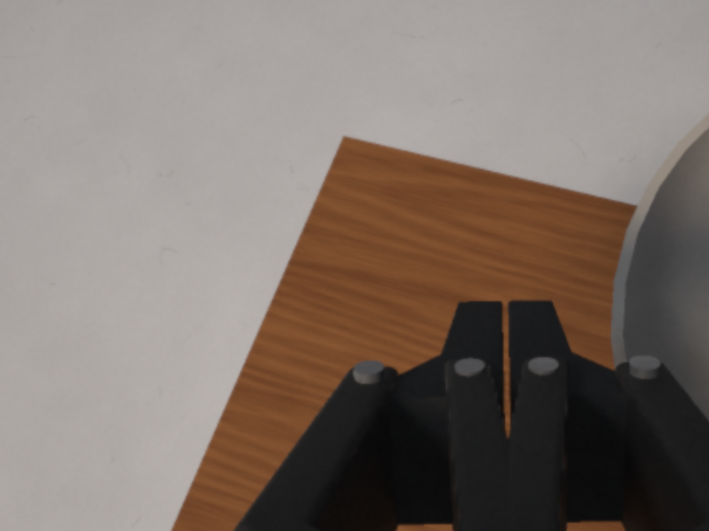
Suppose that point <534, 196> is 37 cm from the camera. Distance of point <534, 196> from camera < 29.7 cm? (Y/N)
N
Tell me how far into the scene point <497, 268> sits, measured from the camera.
36.2 cm
